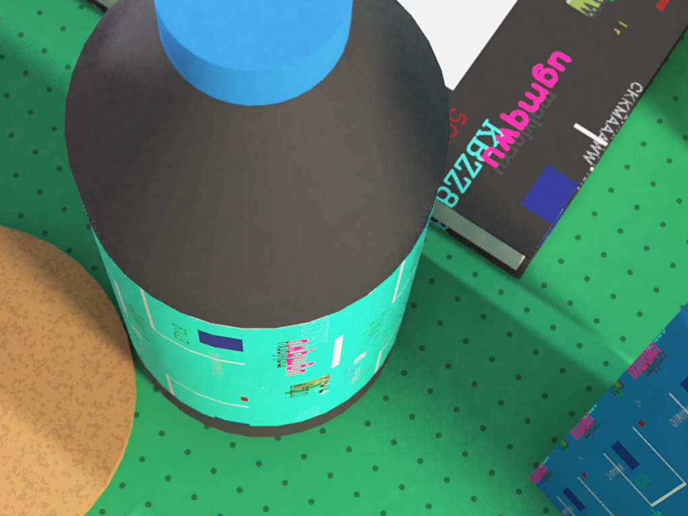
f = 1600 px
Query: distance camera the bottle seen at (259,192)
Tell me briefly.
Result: Around 26.2 centimeters.
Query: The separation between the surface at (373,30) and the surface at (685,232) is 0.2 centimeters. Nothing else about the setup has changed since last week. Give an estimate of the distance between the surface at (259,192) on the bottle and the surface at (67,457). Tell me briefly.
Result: I'd say 15.1 centimeters.
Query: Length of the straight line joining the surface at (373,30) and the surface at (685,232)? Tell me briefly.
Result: I think there's been a mix-up: it looks like 17.3 centimeters, not 0.2 centimeters.
